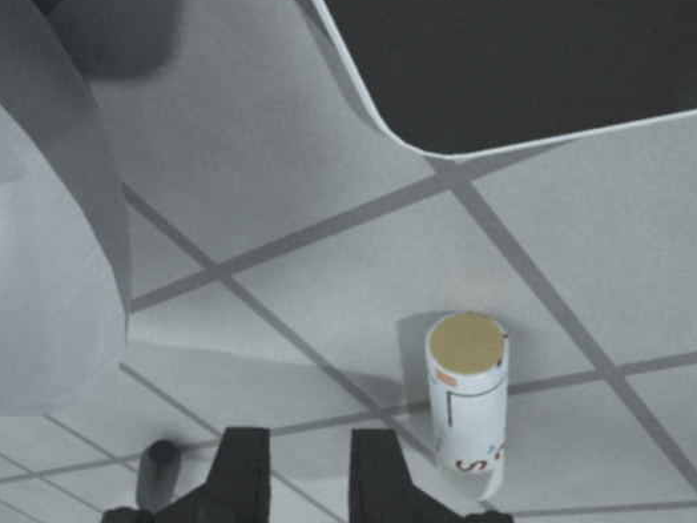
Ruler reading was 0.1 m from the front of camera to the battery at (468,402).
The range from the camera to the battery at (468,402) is 0.1 m.
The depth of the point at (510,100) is 0.07 m.
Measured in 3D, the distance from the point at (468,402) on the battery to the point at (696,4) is 0.06 m.
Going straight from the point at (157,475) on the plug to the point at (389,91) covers 0.12 m.
